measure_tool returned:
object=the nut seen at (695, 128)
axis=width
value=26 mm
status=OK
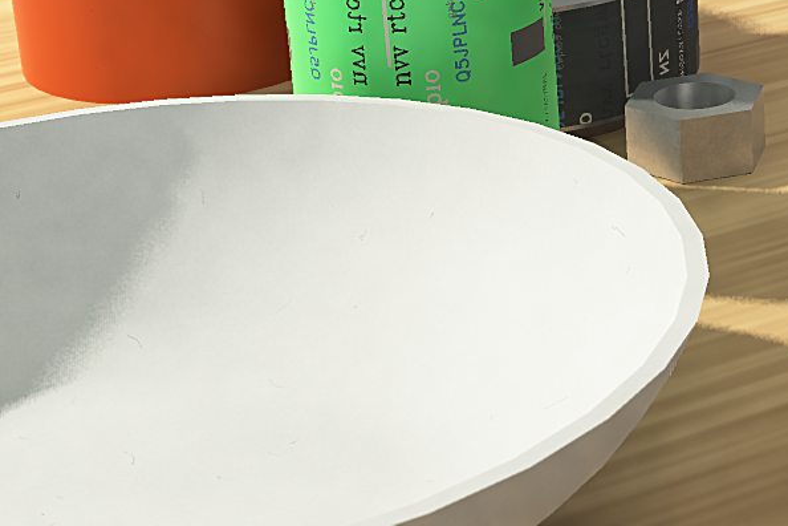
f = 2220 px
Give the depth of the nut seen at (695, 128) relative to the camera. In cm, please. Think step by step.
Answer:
Real size ≈ 2.6 cm, as given
Endpoints: (627, 131), (765, 126)
Size in the image = √((765 − 627)² + (131 − 126)²) = 138 px
Depth = focal length × real size ÷ size in the image = 2220 × 2.6 ÷ 138 = 41.8 cm
